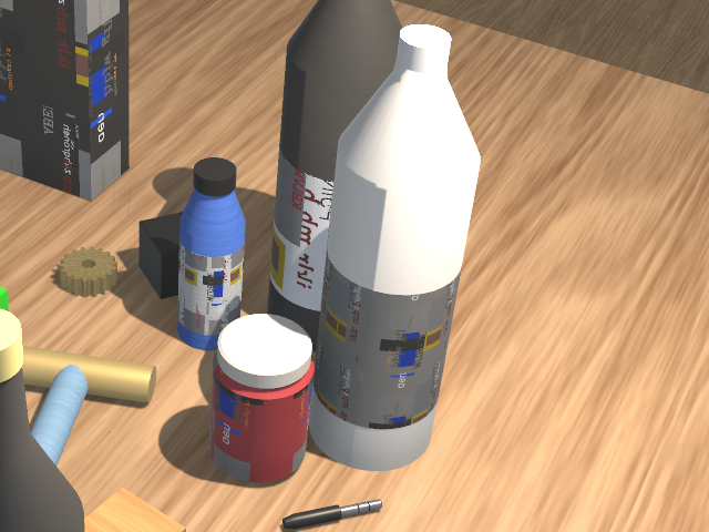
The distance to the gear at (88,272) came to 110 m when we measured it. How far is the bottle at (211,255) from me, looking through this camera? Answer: 96.7 centimeters
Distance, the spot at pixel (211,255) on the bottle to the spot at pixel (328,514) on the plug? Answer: 20.6 centimeters
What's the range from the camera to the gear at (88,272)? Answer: About 105.6 centimeters, going by the photo. Is 110 m a typo?
